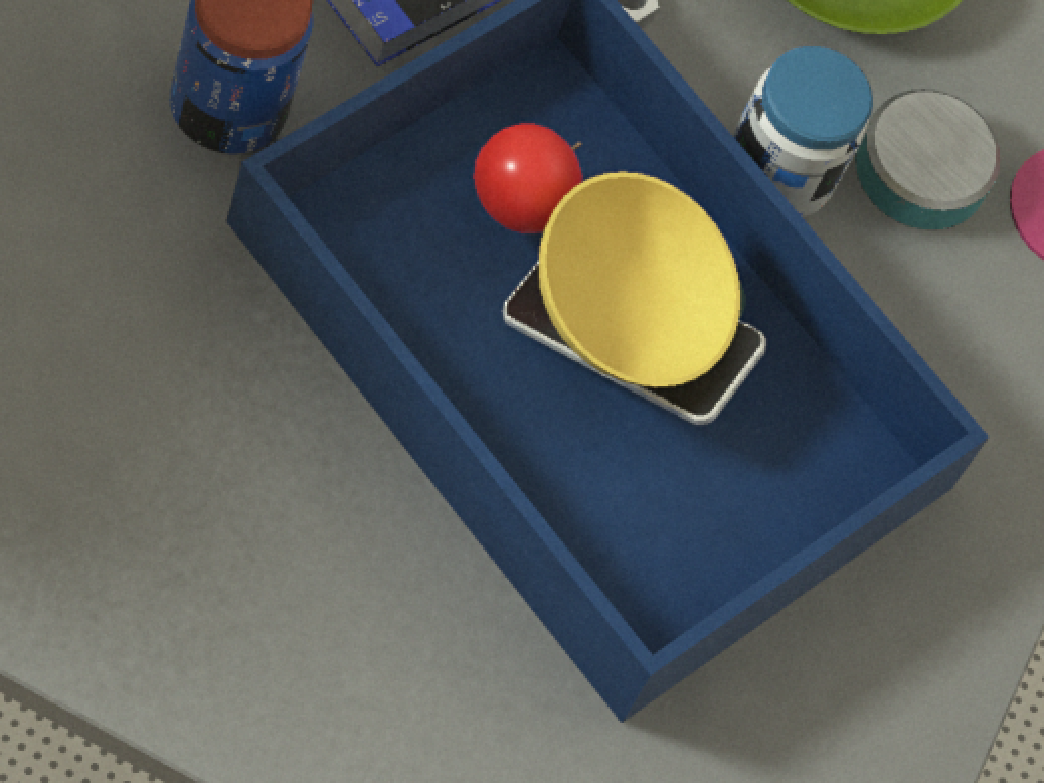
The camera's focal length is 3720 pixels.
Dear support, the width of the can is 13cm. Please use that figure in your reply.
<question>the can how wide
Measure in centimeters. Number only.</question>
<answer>13</answer>
